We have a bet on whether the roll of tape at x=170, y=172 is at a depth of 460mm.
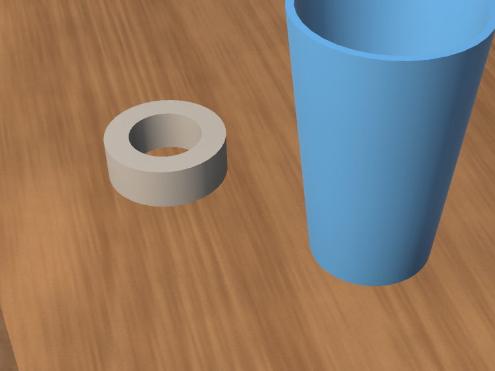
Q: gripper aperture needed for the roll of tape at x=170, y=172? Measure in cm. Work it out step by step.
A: Depth ≈ 40.2 cm
Edge pixels: (107, 160), (226, 146)
Size in the image = √((226 − 107)² + (160 − 146)²) = 120 px
Focal length ≈ 930 px
Actual size = depth × size in the image / focal length = 40.2 × 120 / 930 = 5.2 cm
